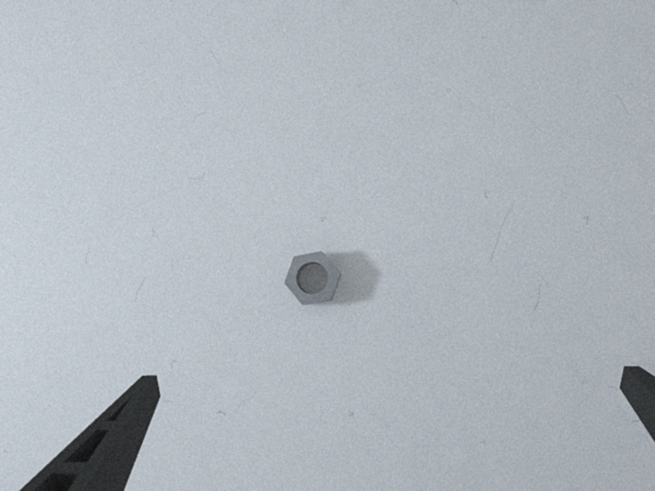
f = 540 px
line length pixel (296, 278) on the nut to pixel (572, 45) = 15 cm
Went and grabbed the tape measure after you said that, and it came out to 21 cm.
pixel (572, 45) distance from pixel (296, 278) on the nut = 21 cm
